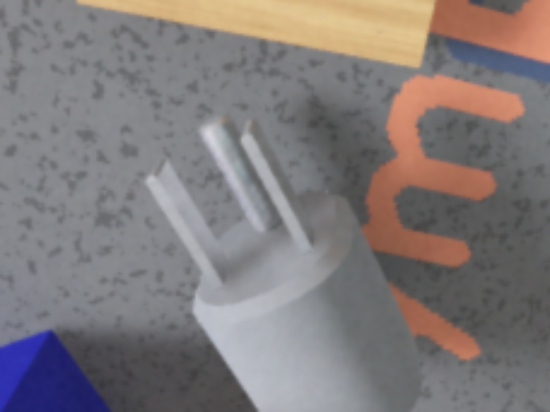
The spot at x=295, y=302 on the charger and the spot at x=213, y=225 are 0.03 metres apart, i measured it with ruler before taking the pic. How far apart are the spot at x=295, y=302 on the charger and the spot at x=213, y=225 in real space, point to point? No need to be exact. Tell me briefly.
It's 0.03 metres, as stated.
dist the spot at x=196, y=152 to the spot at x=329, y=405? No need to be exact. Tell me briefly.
0.04 metres
